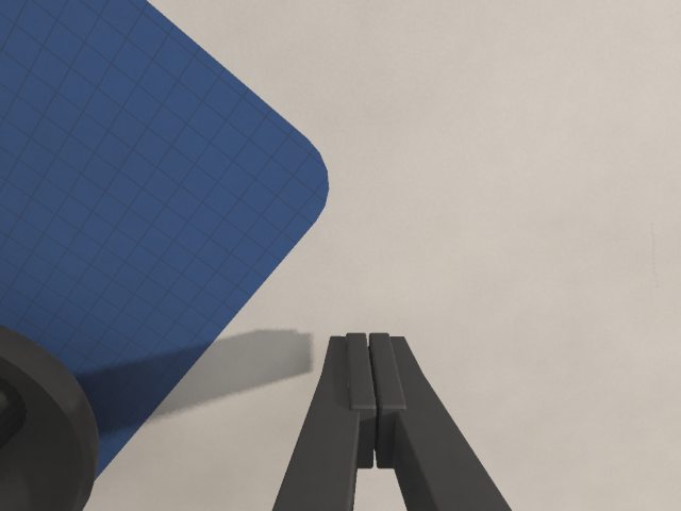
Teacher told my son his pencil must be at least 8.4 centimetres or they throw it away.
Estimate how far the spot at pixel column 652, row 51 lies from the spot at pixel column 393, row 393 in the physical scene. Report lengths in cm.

11.5

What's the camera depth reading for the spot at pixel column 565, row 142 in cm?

11.9

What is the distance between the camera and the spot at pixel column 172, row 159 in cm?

12

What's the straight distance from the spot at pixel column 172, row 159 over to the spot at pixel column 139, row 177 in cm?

1.2

